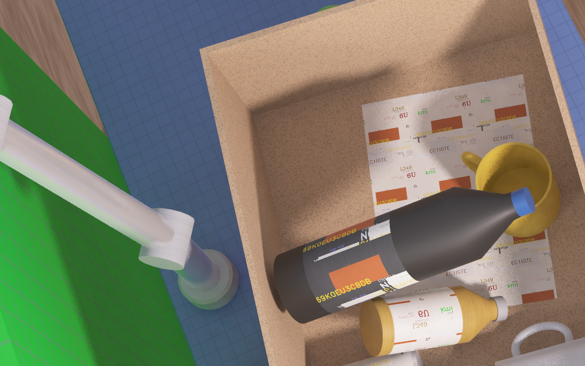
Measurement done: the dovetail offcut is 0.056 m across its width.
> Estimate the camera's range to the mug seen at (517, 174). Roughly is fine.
2.4 m
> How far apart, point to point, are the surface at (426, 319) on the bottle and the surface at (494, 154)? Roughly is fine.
0.2 m
